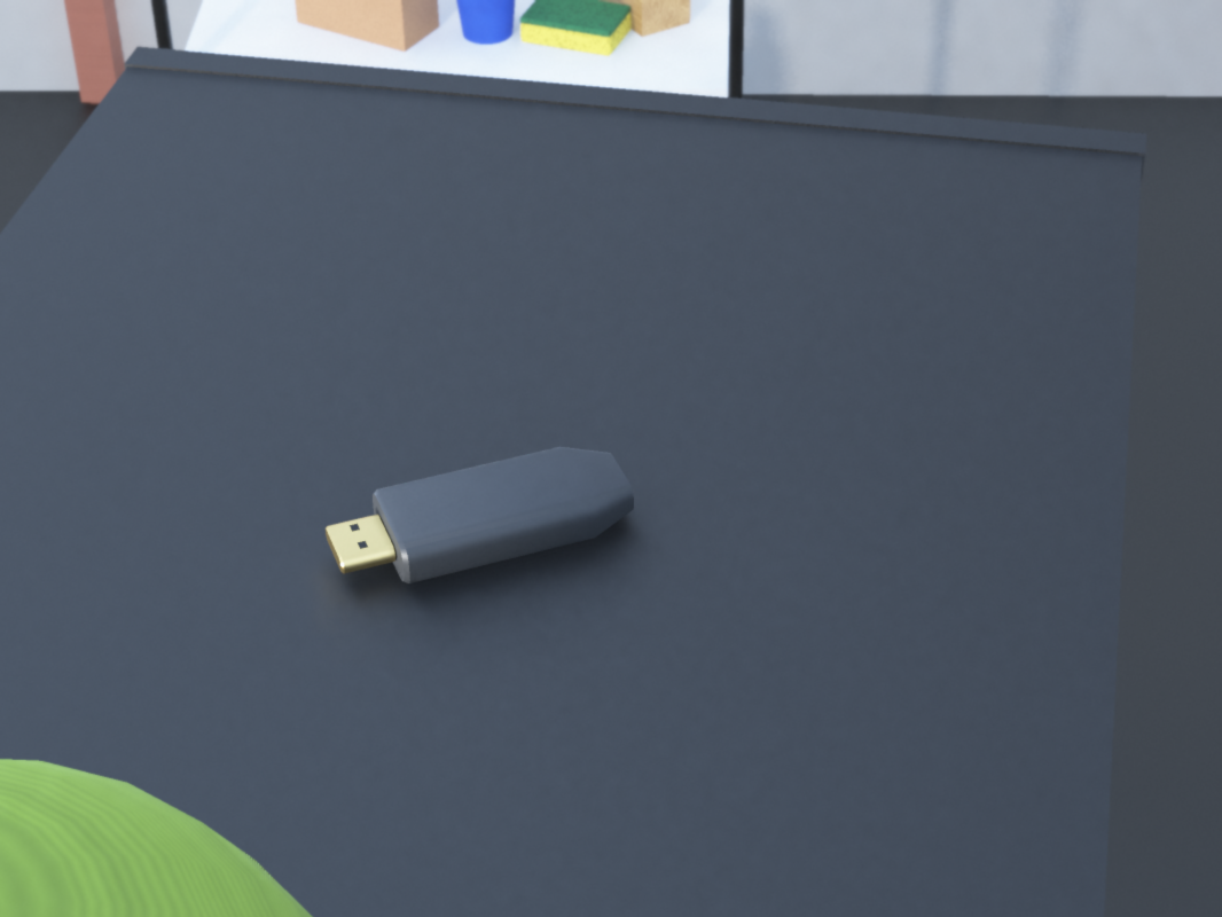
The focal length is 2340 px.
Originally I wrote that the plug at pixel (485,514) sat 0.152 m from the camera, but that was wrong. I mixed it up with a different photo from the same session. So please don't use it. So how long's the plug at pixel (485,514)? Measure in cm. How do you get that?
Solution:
Distance from the camera ~ 29.2 cm
Opposite edges: (333, 551), (626, 479)
Size in pixels = sqrt((626 - 333)**2 + (551 - 479)**2) = 302 px
True size = distance from the camera * size in pixels / focal length = 29.2 * 302 / 2340 = 3.8 cm
